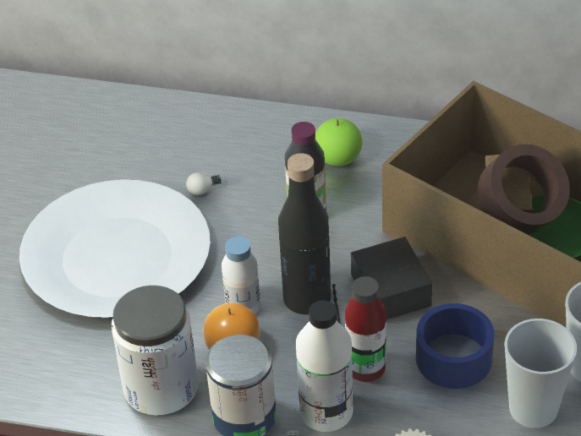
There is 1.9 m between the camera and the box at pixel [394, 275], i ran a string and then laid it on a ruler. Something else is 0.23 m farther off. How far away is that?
Going by the figure you gave, it's 2.13 m.
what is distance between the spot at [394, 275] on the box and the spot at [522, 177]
Straight-line distance, the spot at [394, 275] on the box to the spot at [522, 177]: 0.22 m.
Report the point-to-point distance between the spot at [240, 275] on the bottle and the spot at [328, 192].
Taking depth into account, the spot at [240, 275] on the bottle and the spot at [328, 192] are 0.25 m apart.
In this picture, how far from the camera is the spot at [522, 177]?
The range from the camera to the spot at [522, 177] is 1.98 m.
